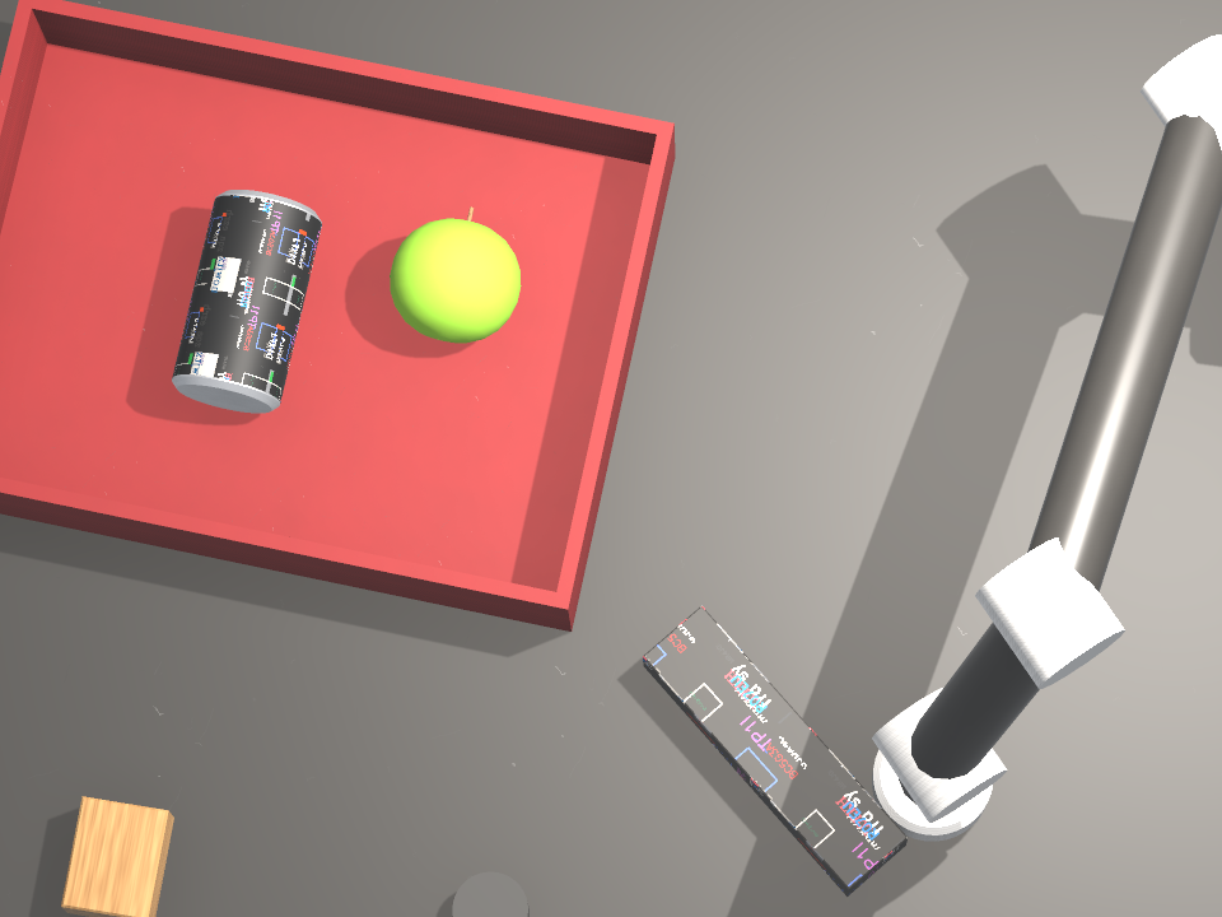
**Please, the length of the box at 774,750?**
0.18 m

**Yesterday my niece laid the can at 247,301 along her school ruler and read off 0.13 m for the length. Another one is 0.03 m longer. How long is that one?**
0.16 m

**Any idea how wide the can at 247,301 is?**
0.07 m

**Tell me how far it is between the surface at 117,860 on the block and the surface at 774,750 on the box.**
0.39 m

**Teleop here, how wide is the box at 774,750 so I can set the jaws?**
0.05 m

